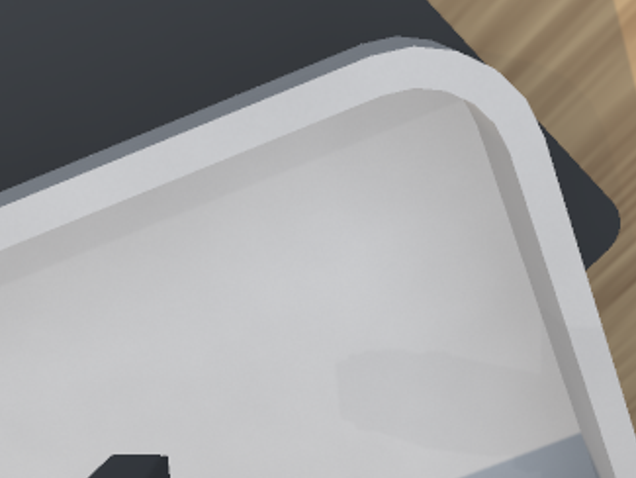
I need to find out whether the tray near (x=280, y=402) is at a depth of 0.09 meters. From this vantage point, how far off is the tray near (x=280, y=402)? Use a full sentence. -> The camera depth at the tray near (x=280, y=402) is 0.191 meters.
